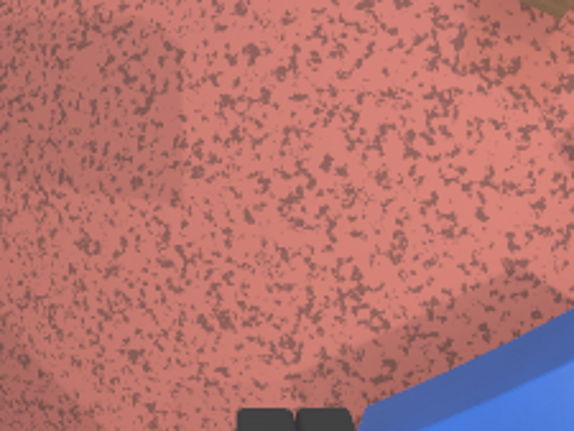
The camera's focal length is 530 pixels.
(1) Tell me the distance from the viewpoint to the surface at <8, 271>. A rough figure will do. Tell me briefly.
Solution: Maybe 26 cm.
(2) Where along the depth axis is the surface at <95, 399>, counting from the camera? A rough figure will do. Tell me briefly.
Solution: Looks like 26 cm.
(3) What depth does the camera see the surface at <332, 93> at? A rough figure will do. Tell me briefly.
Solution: Somewhere near 20 cm.
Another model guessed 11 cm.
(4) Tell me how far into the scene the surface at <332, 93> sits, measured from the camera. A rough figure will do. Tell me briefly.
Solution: Depth: 20 cm.
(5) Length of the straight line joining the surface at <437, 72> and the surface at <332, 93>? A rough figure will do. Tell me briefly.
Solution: roughly 4 cm
